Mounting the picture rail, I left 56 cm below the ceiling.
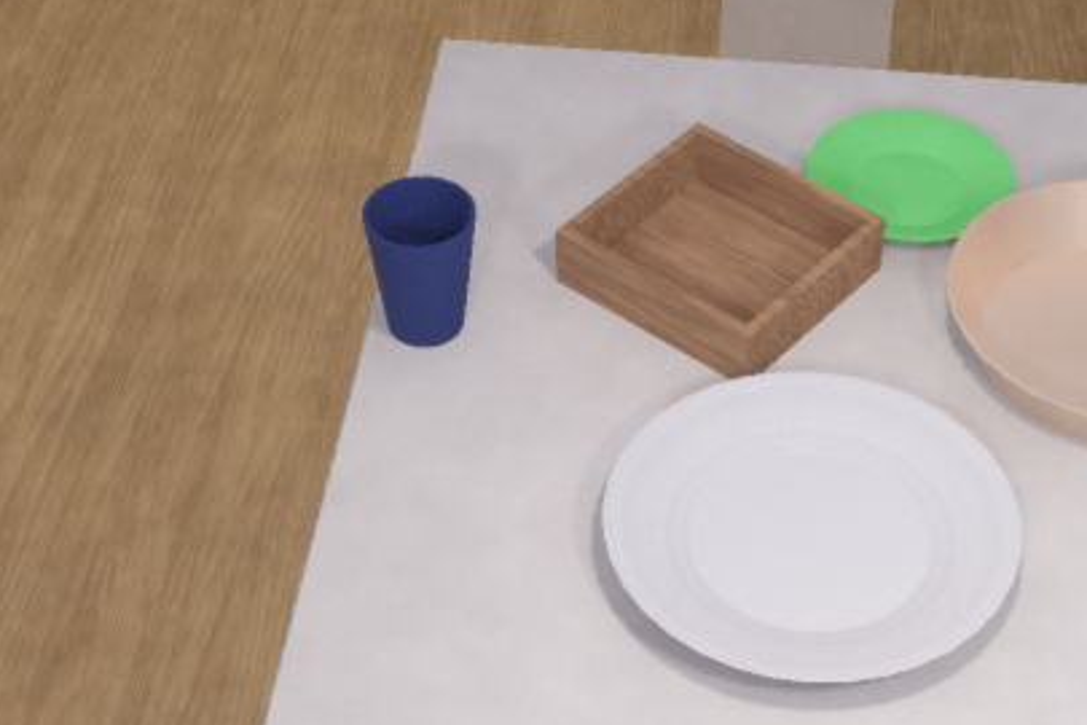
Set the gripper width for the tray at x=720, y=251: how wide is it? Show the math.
Depth ≈ 158.5 cm
Endpoints: (610, 188), (830, 311)
Apparent span = √((830 − 610)² + (311 − 188)²) = 252 px
Focal length ≈ 2370 px
Actual span = depth × apparent span ÷ focal length = 158.5 × 252 ÷ 2370 = 16.9 cm
